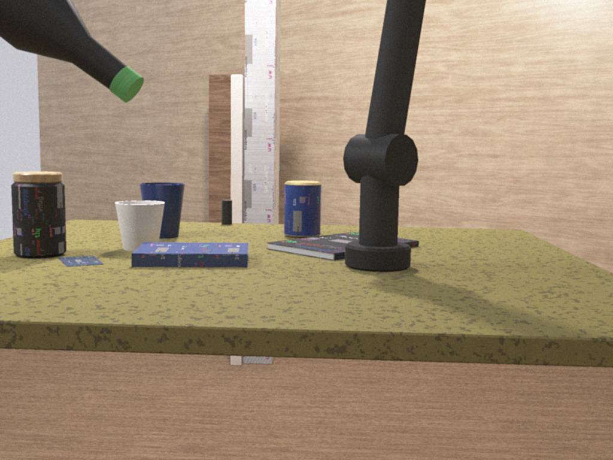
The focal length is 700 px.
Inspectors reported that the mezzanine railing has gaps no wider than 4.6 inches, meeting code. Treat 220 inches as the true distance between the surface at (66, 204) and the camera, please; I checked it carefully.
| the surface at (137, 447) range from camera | 84.7 inches |
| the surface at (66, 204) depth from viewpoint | 220 inches |
